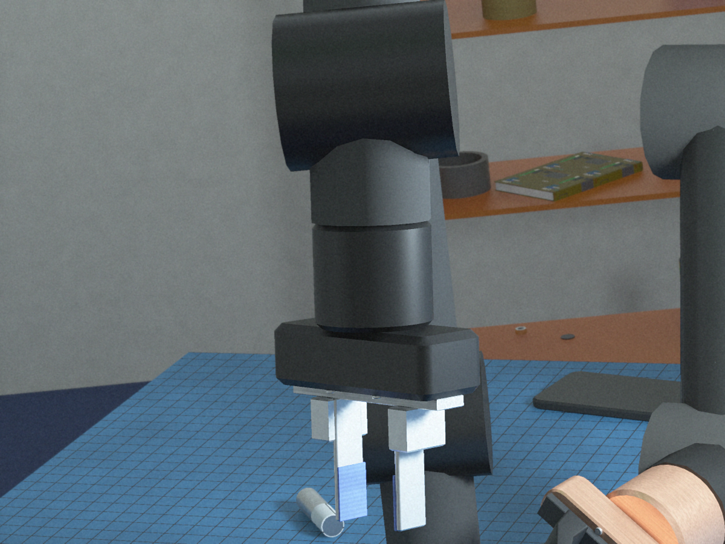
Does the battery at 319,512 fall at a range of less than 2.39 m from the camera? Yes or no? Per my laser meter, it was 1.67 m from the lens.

Yes.

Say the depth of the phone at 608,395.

The depth is 1.83 m.

